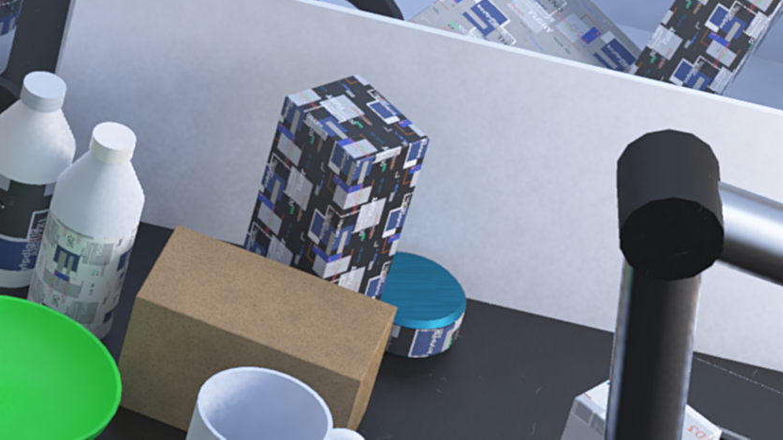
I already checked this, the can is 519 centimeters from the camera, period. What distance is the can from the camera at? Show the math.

Depth = 519.0 cm, as given
Answer: 519.0 cm
